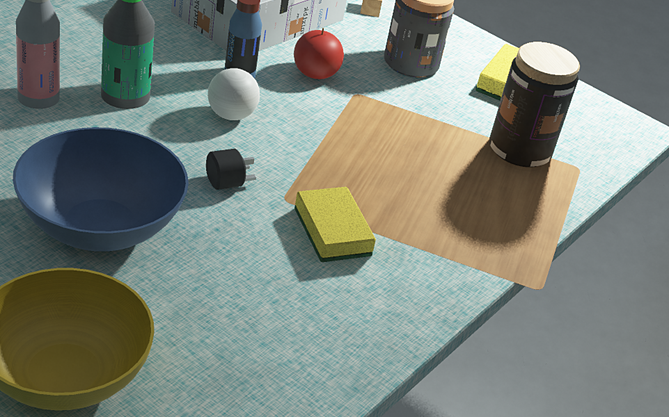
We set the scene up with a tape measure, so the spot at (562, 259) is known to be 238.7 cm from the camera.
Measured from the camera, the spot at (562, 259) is 238.7 cm away.
